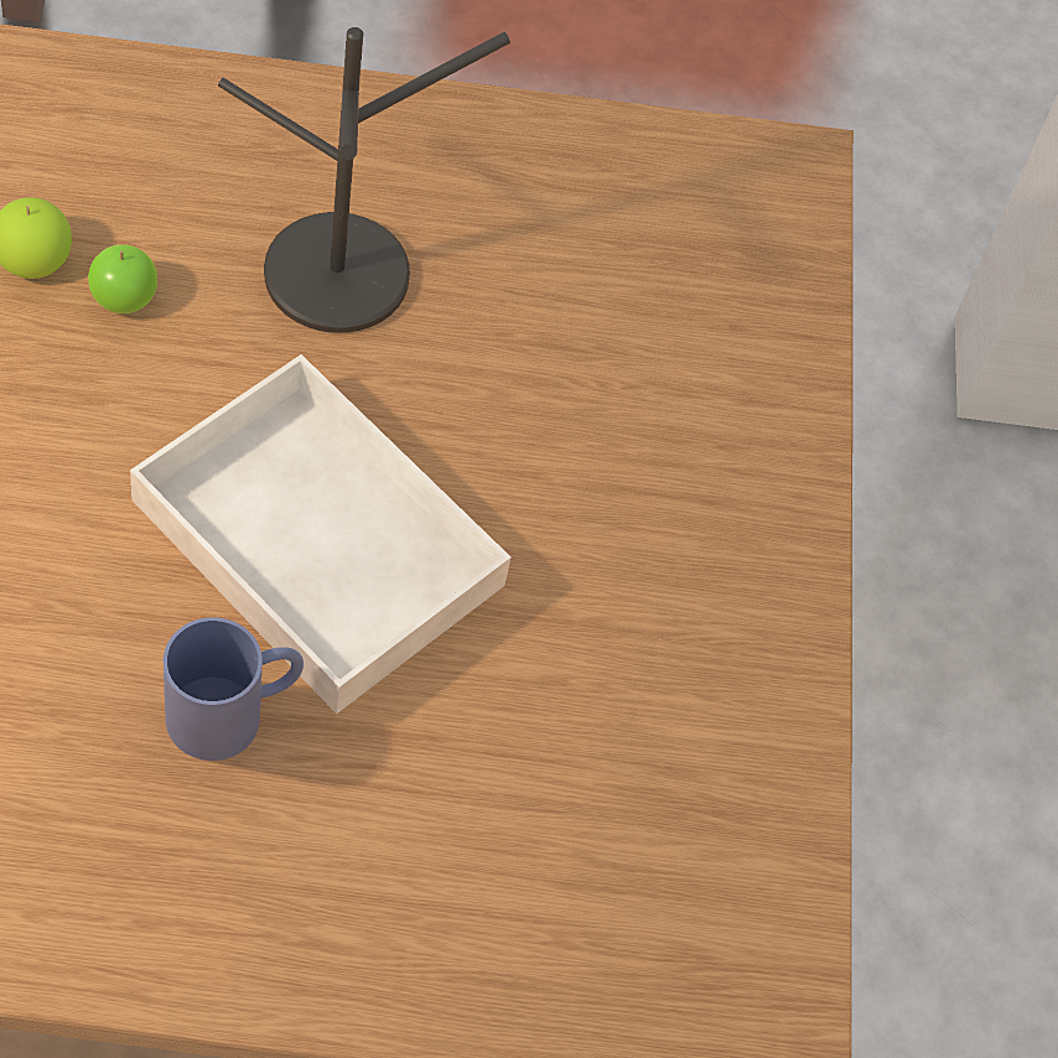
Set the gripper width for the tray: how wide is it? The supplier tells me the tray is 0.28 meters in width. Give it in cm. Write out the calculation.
True size ≈ 28.0 cm (your figure)
No estimate is needed, so the answer is 28.0 cm.
